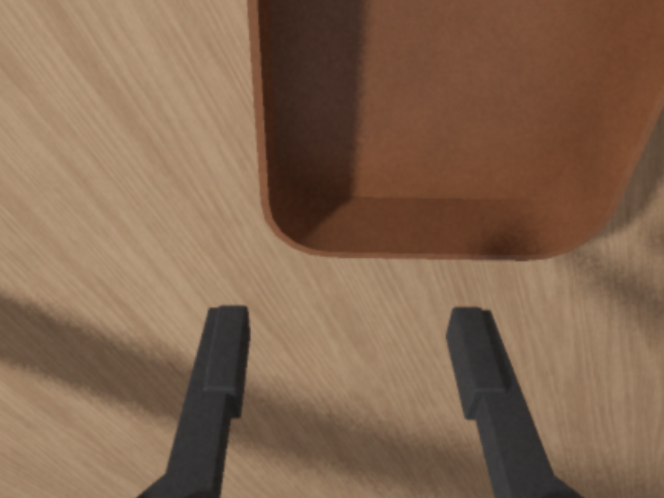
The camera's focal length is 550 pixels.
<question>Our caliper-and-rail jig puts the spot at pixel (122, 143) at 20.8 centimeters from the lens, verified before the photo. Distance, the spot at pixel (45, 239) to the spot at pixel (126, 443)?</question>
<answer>17.8 centimeters</answer>
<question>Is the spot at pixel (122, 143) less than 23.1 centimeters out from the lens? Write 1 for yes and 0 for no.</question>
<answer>1</answer>
